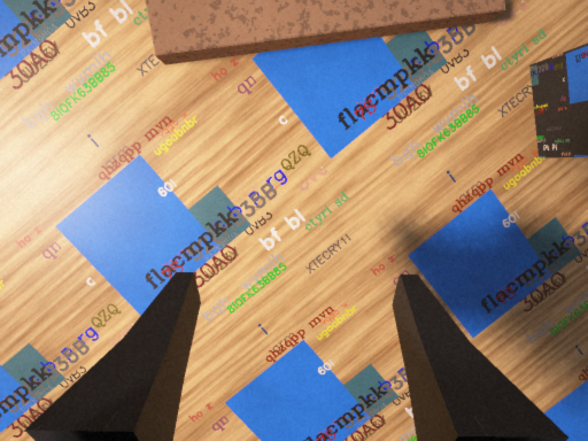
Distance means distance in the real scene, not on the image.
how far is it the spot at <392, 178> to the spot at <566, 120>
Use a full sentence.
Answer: Measured in 3D, the distance from the spot at <392, 178> to the spot at <566, 120> is 0.11 m.
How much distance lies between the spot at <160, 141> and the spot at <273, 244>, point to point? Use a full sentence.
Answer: Measured in 3D, the distance from the spot at <160, 141> to the spot at <273, 244> is 0.1 m.
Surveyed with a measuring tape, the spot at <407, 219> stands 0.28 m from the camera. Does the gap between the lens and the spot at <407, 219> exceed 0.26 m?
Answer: Yes.
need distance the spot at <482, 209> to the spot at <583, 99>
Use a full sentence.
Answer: The Euclidean distance from the spot at <482, 209> to the spot at <583, 99> measures 0.09 m.
